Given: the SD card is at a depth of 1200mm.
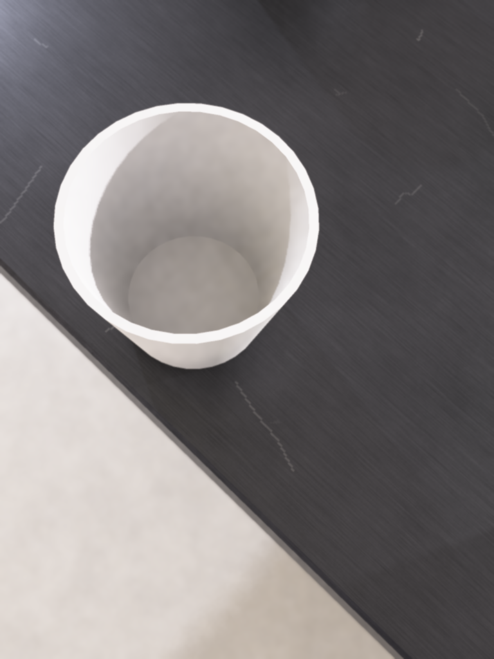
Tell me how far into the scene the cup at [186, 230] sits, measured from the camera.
323mm
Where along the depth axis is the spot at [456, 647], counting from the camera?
286mm
